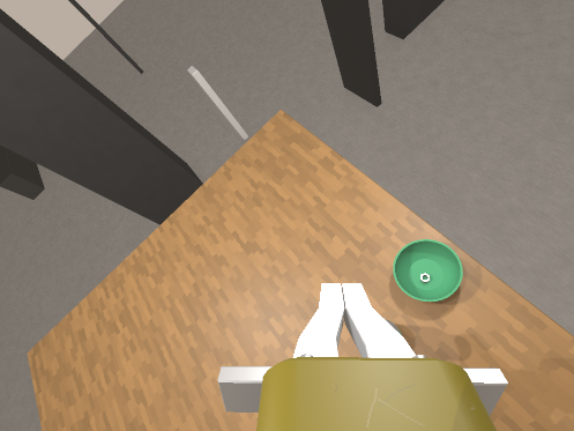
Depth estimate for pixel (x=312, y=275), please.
55.5 centimetres
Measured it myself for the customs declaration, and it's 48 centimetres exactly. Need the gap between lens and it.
48 centimetres
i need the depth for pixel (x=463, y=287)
39.5 centimetres
